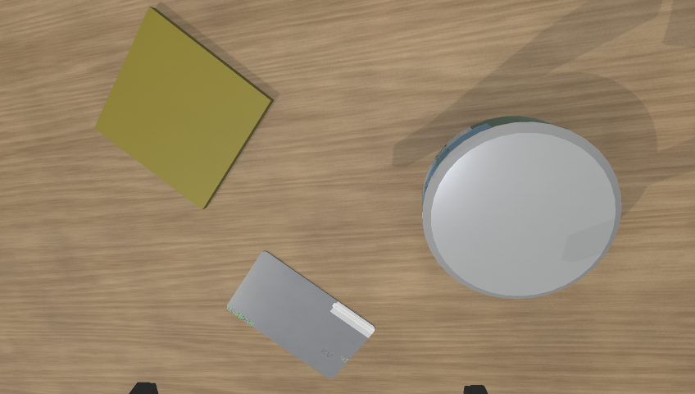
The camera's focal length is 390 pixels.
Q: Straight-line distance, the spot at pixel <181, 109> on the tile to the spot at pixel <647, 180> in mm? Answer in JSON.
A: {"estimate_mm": 246}
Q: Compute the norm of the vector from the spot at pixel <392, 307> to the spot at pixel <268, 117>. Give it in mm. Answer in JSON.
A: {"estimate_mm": 134}
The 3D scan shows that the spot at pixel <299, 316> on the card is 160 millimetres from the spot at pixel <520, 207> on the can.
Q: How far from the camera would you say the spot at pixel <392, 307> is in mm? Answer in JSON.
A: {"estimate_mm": 253}
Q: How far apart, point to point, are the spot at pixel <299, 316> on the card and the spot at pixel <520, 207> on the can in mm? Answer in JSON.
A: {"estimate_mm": 160}
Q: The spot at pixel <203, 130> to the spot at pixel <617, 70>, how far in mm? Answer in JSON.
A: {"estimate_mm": 224}
